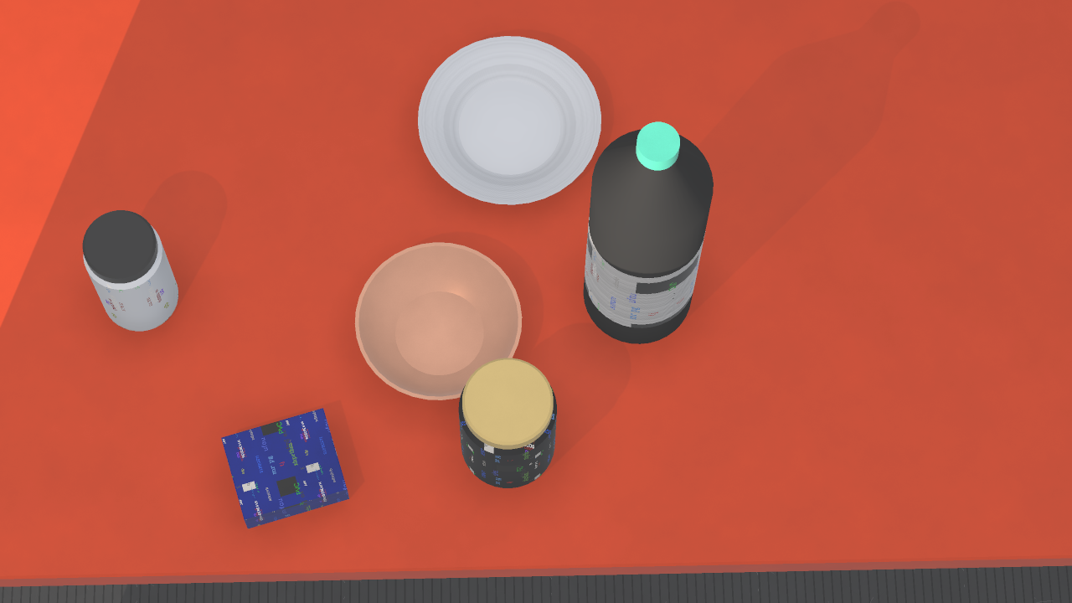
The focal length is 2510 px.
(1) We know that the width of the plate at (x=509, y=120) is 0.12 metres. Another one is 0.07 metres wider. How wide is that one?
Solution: 0.19 metres
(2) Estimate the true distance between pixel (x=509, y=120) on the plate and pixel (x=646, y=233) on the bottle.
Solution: 0.25 metres
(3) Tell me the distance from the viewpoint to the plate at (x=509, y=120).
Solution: 1.66 metres
